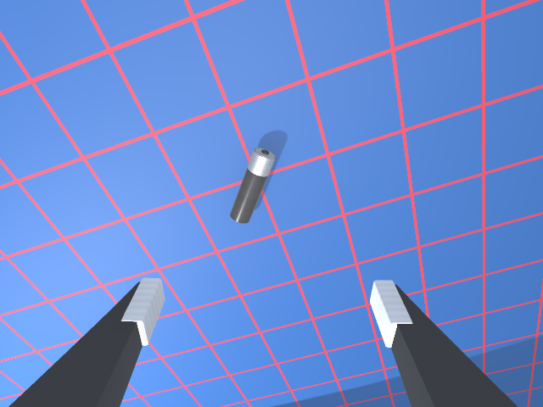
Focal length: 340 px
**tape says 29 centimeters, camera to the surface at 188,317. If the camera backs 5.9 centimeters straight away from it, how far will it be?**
34.9 centimeters

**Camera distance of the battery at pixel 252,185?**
21.1 centimeters

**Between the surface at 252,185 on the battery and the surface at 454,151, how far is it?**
13.5 centimeters

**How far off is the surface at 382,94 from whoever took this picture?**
20 centimeters

